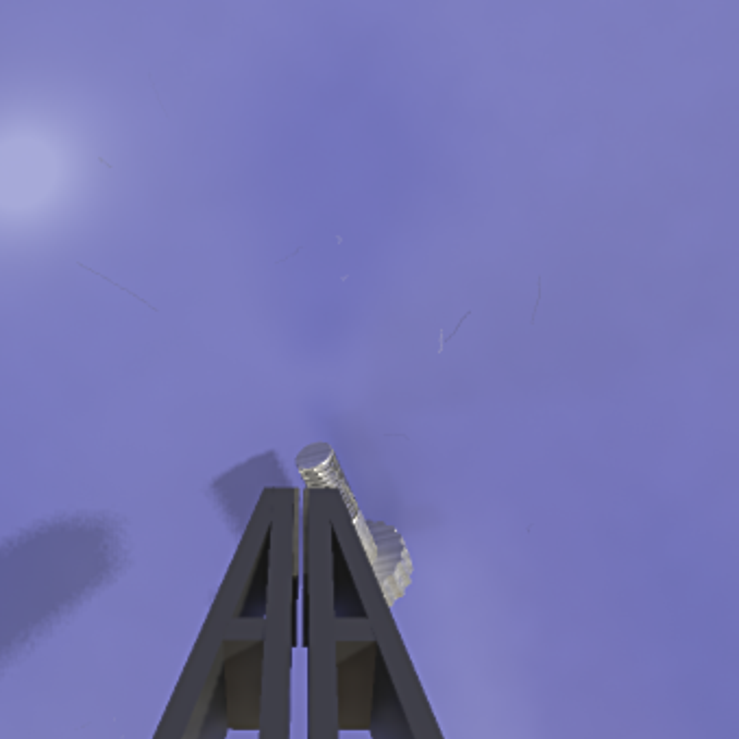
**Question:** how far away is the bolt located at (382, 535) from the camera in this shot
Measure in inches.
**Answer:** Approx. 6.8 inches

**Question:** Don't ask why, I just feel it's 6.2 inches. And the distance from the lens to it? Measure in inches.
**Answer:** Approx. 6.8 inches

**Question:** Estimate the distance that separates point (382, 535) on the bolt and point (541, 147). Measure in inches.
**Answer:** Approx. 3.4 inches

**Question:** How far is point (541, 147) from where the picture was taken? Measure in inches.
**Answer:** Approx. 5.1 inches

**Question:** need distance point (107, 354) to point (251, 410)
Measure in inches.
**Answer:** Approx. 1.2 inches

